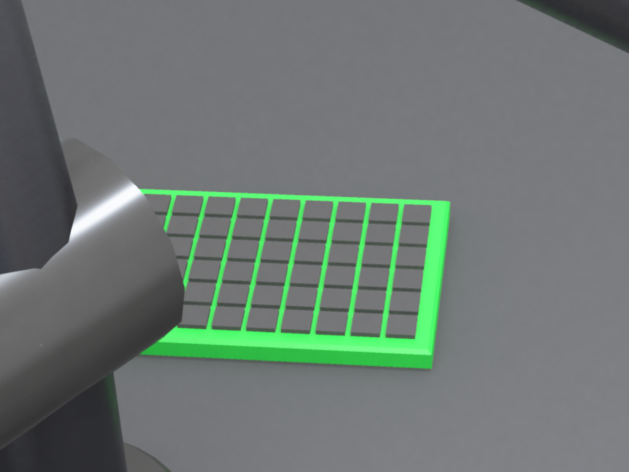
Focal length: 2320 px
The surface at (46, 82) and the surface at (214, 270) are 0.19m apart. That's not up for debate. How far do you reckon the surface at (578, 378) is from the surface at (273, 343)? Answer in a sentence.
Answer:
It comes to 0.13m.
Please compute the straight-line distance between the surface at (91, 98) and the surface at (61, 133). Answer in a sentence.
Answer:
I get 0.03m.
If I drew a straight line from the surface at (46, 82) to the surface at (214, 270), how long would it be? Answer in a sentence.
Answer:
I'll go with the given 0.19m.
